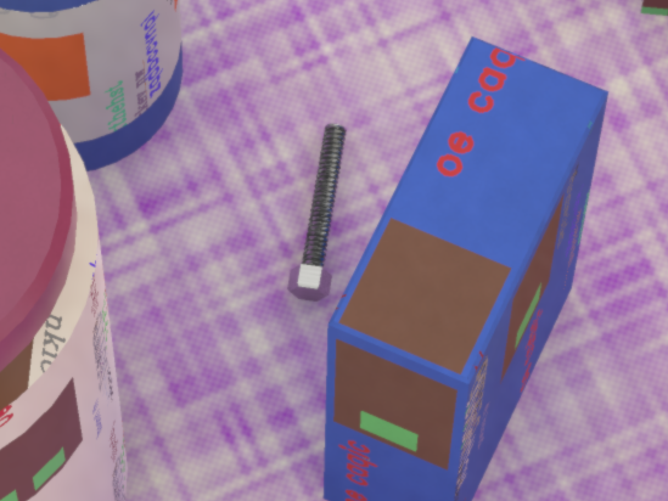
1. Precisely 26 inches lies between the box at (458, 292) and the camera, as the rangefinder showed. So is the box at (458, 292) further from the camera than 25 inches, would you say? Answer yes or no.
Yes
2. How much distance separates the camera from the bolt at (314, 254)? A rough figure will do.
30 inches
